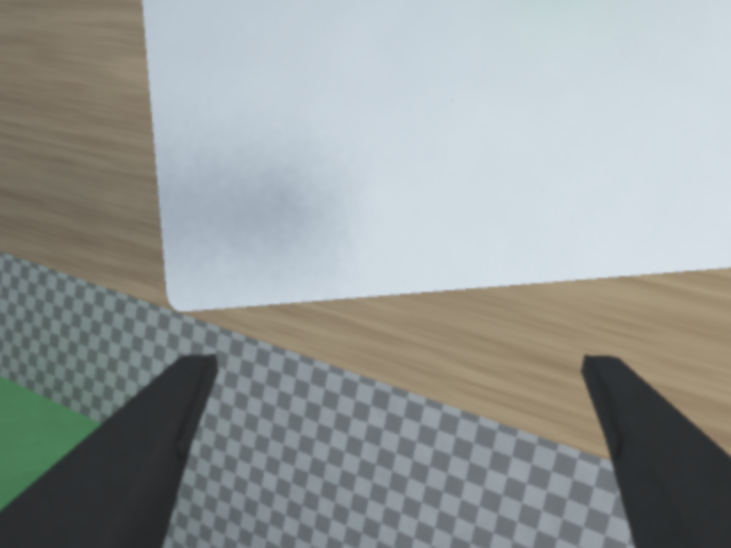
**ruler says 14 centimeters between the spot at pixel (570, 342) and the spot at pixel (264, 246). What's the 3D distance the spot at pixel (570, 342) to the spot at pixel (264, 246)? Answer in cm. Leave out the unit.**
14

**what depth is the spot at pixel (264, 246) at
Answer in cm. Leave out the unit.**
29.3

